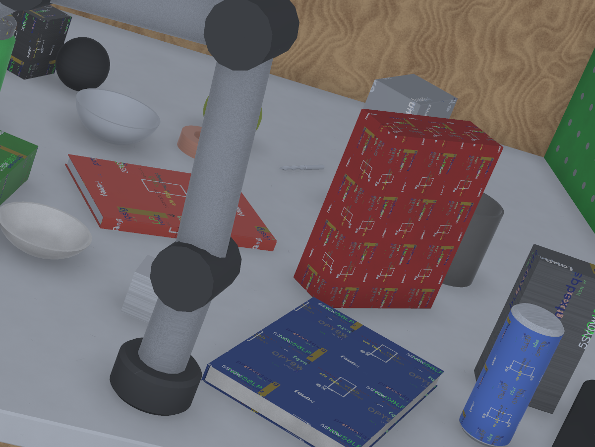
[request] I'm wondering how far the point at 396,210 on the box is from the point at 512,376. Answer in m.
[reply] 0.238
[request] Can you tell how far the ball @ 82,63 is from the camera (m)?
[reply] 1.811
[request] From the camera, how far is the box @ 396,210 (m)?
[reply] 1.537
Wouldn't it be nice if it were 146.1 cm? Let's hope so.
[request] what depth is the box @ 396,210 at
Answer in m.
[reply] 1.537
